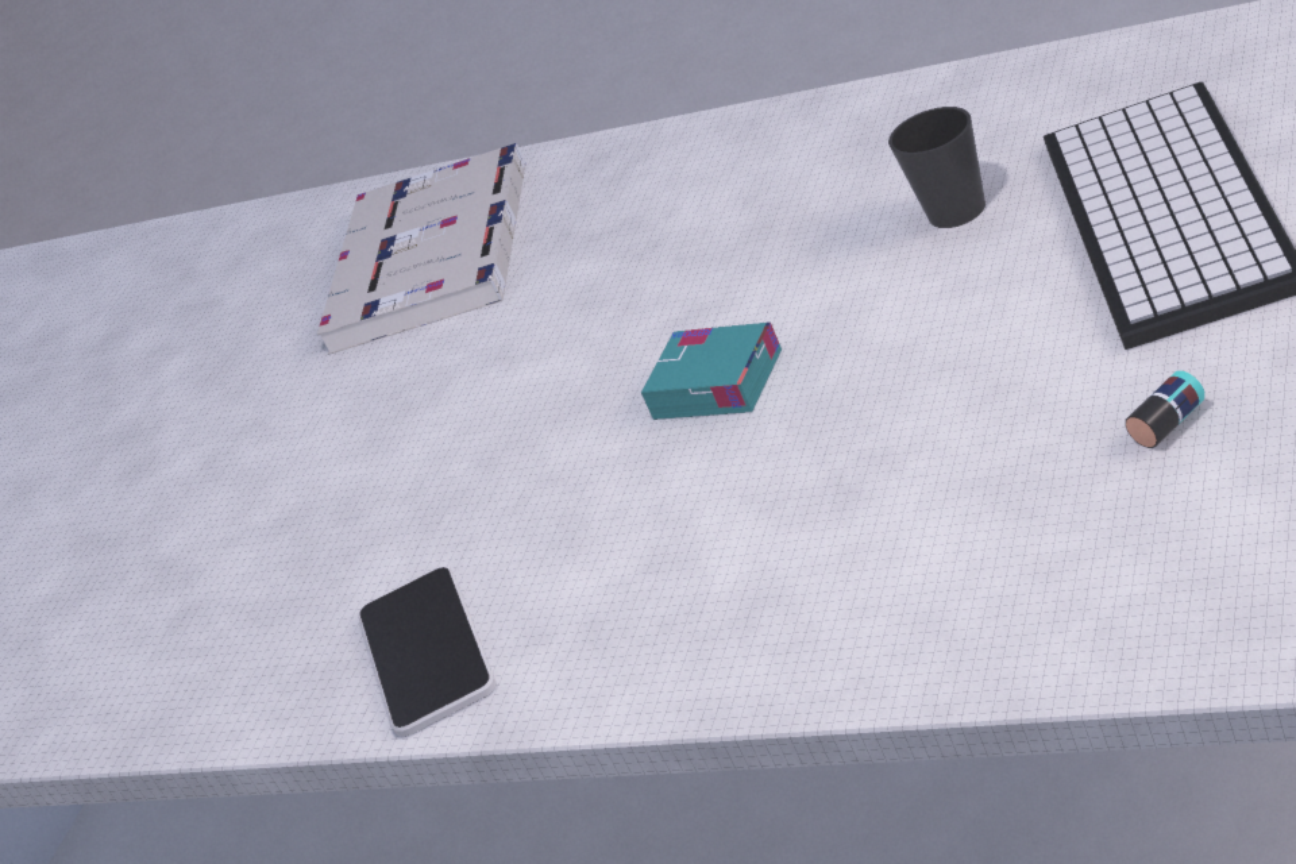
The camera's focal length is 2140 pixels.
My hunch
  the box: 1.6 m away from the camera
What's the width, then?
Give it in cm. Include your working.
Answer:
Depth: about 160.2 cm
Endpoints: (649, 375), (772, 366)
Span in pixels = sqrt((772 - 649)^2 + (375 - 366)^2) = 123 px
Real span = depth * span in pixels / focal length = 160.2 * 123 / 2140 = 9.2 cm
